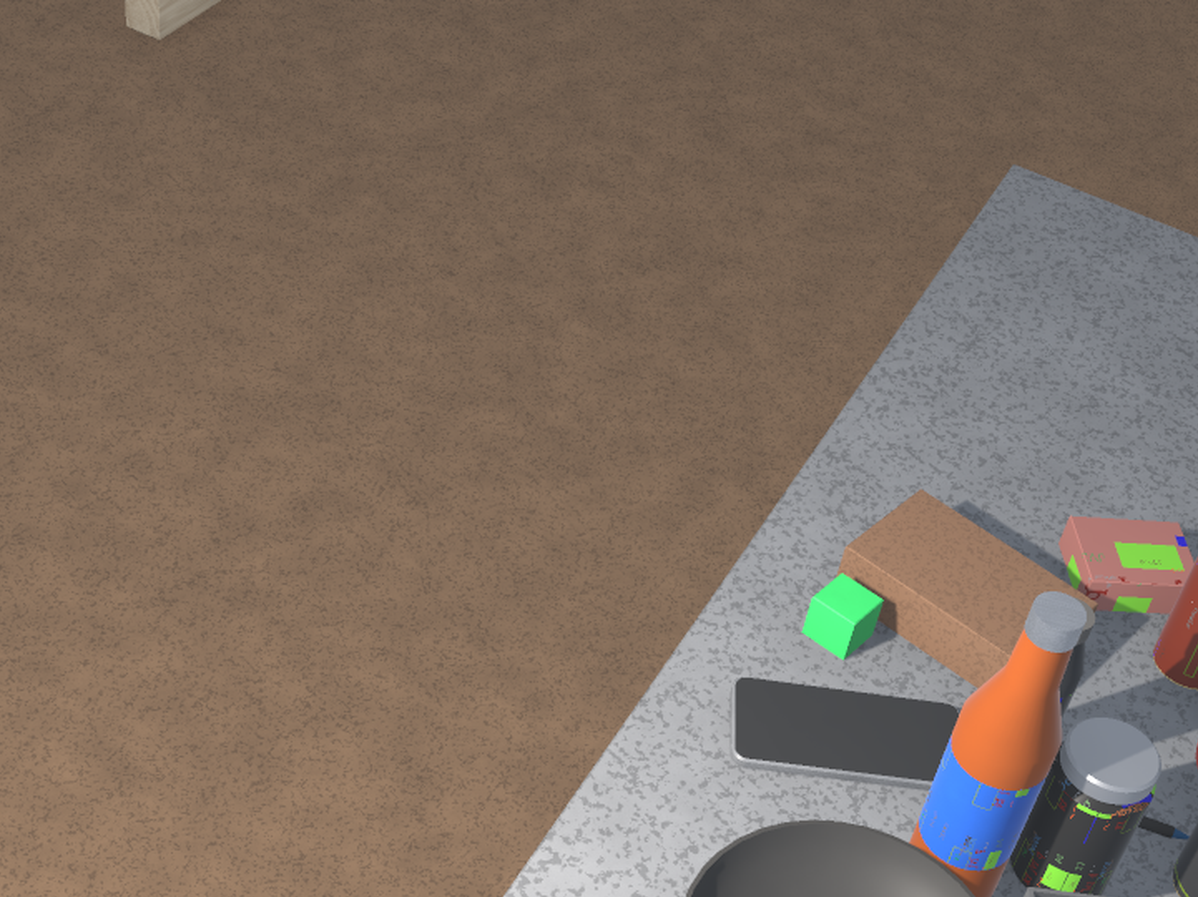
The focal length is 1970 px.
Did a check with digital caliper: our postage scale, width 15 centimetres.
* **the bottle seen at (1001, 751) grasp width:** 6 centimetres.
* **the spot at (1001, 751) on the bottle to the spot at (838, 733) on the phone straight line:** 19 centimetres.
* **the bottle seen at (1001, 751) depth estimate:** 111 centimetres.
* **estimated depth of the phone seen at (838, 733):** 128 centimetres.
